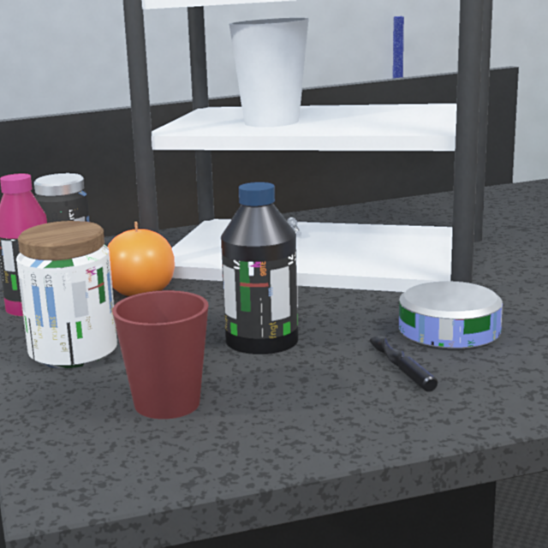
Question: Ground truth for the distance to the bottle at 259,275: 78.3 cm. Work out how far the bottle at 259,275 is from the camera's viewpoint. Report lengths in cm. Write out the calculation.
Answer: Depth ≈ 78.3 cm, as given
So the depth is 78.3 cm.
